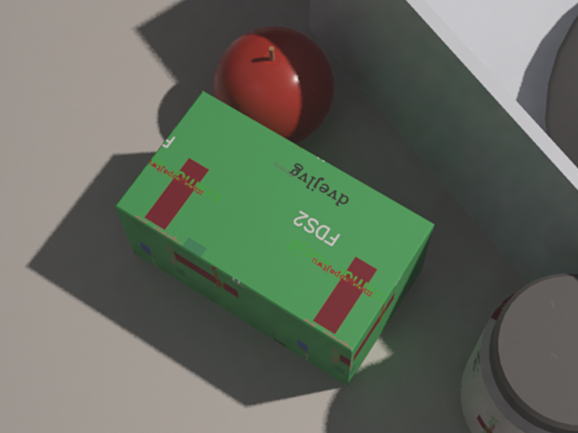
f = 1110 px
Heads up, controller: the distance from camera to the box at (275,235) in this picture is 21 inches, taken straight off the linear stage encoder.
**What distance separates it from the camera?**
21 inches

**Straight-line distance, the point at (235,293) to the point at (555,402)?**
approx. 6.5 inches

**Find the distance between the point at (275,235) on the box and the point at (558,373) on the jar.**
approx. 5.8 inches

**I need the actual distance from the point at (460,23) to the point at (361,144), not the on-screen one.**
approx. 3.8 inches

